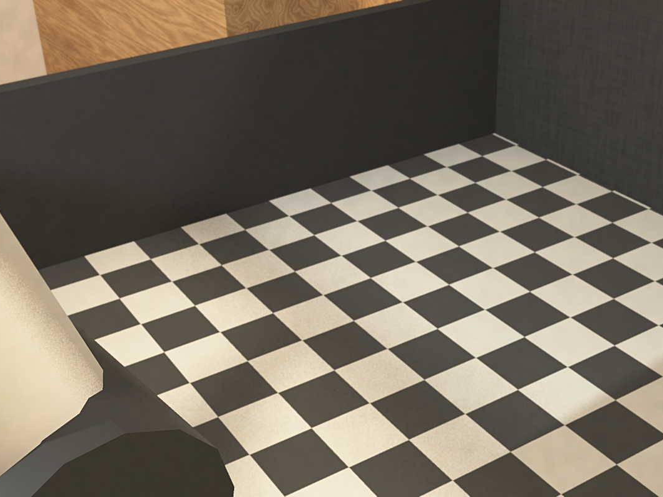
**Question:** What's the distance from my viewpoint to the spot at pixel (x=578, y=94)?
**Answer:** 99.4 cm

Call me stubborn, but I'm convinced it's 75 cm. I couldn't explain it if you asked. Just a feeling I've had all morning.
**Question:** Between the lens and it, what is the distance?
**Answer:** 99.4 cm

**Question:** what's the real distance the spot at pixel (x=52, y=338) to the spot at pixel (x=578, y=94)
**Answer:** 77.5 cm

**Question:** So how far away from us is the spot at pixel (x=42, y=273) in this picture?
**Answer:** 89 cm

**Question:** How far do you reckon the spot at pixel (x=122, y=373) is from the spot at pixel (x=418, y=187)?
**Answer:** 66.8 cm

